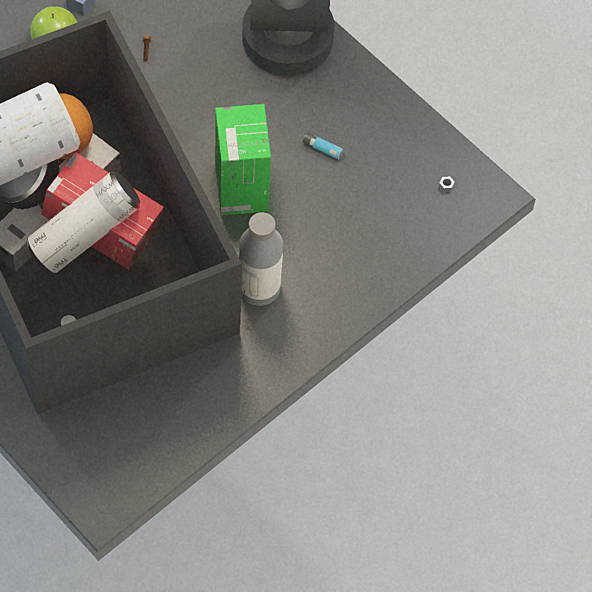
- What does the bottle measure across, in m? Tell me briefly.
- The bottle: about 0.05 m.
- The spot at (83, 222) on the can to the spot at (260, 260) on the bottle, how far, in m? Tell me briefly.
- About 0.21 m.
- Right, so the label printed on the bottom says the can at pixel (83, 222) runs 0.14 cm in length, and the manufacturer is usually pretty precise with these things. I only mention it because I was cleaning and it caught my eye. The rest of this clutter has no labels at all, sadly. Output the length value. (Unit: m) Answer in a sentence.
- About 0.14 m, going by the photo. Is 0.14 cm a typo?
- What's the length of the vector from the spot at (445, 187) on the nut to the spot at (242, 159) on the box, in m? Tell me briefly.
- Approximately 0.28 m.
